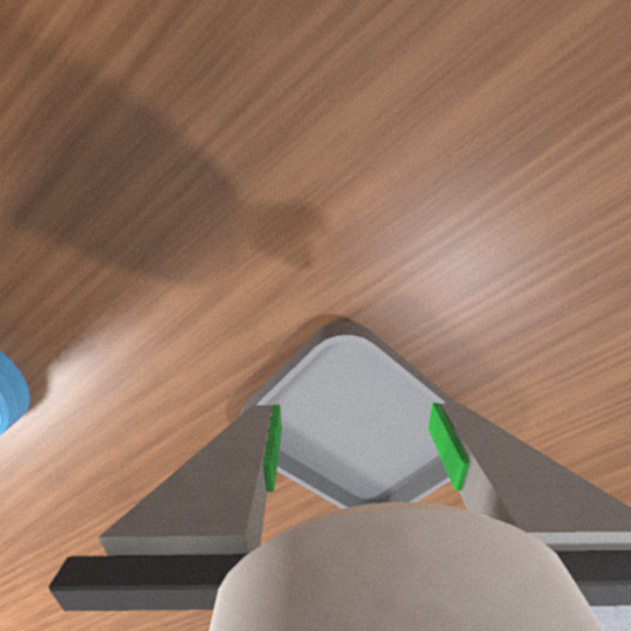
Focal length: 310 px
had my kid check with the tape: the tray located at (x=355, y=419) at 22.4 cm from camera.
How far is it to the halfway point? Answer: 11.2 cm
